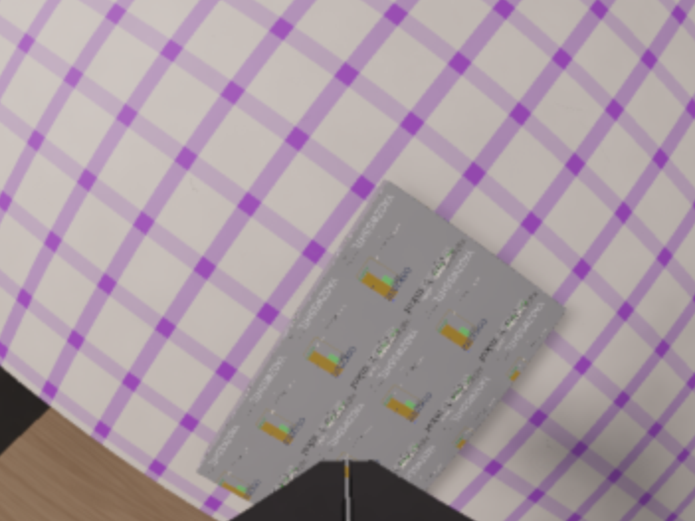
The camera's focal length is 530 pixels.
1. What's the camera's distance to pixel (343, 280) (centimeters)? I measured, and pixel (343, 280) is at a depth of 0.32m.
32
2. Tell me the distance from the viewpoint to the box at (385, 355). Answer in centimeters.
32.9
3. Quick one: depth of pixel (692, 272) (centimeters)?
35.8
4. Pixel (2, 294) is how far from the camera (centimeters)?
34.7
